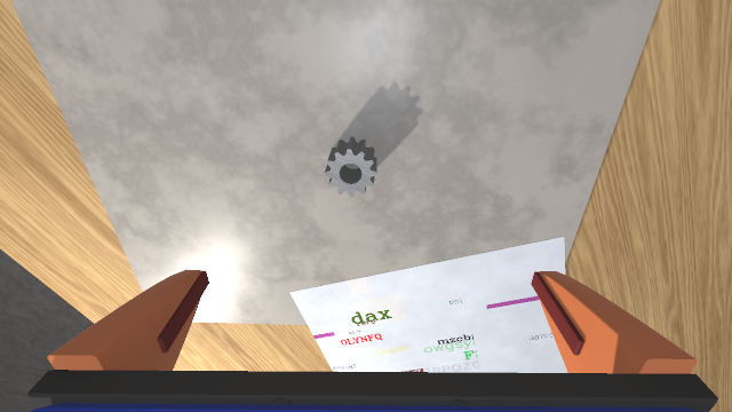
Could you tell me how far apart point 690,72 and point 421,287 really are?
20.8 centimeters
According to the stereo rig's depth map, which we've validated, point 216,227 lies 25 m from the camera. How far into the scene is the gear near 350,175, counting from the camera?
21.3 centimeters
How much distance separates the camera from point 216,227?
Roughly 24.9 centimeters. The 25 m figure must have the wrong number or unit.
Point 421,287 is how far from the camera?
27 centimeters
